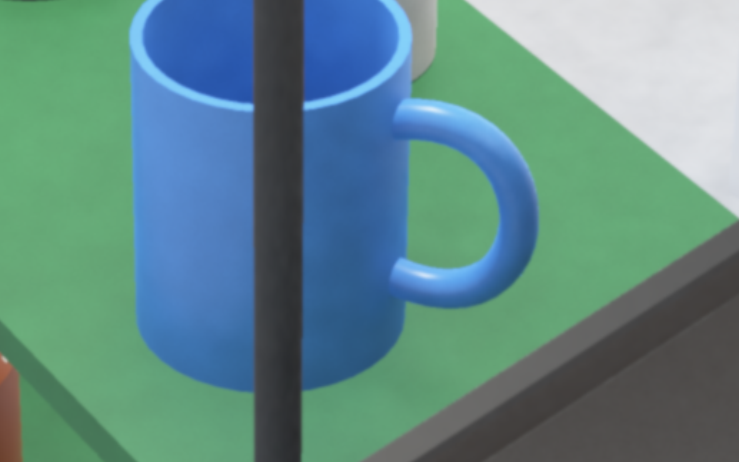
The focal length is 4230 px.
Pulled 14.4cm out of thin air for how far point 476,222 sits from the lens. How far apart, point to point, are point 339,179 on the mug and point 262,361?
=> It's about 9.4cm.
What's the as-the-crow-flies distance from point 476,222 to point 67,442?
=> I'd say 40.1cm.
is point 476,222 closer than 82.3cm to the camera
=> no
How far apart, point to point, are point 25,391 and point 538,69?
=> I'd say 38.7cm.
